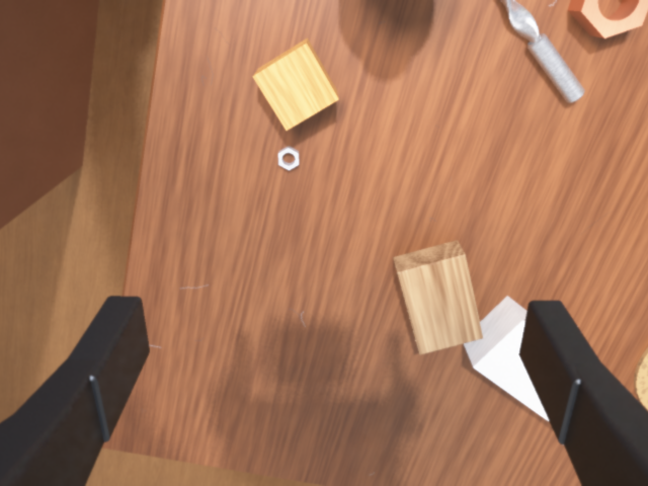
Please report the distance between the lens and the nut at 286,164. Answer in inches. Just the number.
15.1
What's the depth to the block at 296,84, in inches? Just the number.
13.1
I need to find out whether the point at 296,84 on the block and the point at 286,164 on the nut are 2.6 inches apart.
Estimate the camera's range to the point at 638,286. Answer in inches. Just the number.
16.9
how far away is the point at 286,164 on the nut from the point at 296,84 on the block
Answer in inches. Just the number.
2.5
